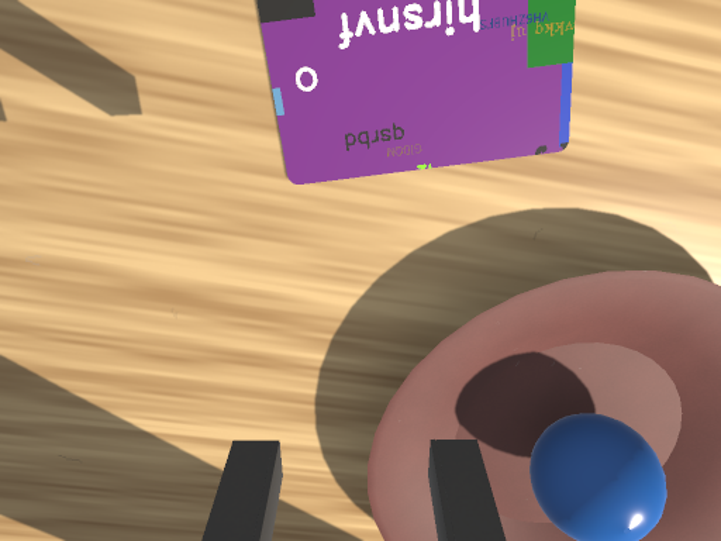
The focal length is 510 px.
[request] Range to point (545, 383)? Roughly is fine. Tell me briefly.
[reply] The z-distance from the camera to point (545, 383) is 7 inches.
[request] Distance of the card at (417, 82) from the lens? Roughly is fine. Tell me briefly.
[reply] The range from the camera to the card at (417, 82) is 6 inches.
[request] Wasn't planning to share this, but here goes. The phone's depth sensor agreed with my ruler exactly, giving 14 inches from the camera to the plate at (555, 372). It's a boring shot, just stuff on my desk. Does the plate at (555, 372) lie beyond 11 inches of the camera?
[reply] Yes
